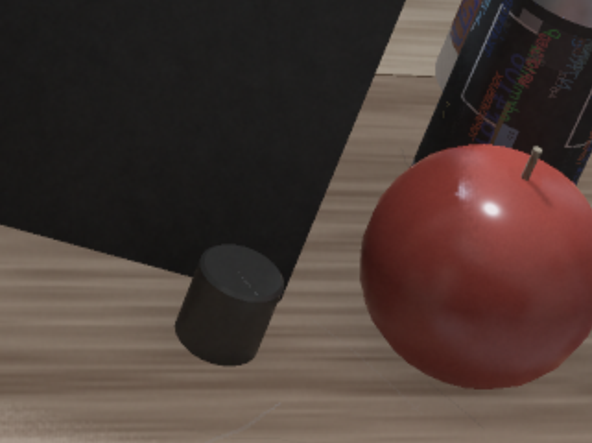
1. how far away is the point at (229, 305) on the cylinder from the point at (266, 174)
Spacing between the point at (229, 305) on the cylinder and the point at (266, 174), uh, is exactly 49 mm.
49 mm.
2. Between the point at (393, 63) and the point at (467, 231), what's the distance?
205 mm.
